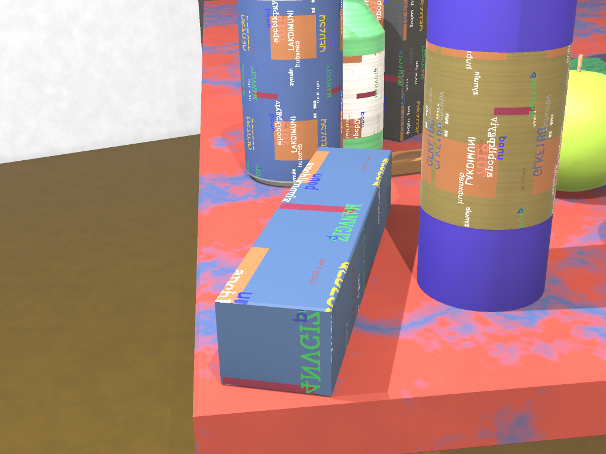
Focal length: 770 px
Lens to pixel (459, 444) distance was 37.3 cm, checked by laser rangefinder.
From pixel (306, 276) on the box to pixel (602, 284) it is 19.4 cm.
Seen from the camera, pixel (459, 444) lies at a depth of 37.3 cm.
